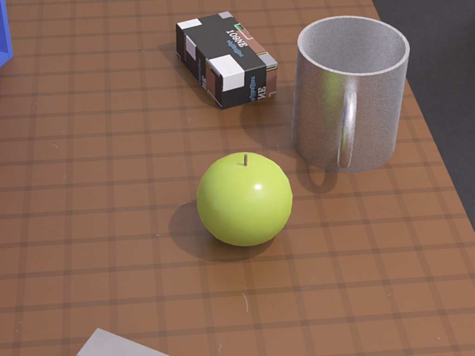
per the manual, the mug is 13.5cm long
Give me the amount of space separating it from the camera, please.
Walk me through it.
Physical size = 13.5 cm, as given
Edges: (335, 172), (357, 16)
Size in the image = √((357 − 335)² + (172 − 16)²) = 158 px
Focal length ≈ 980 px
Distance from the camera = focal length × physical size ÷ size in the image = 980 × 13.5 ÷ 158 = 83.7 cm
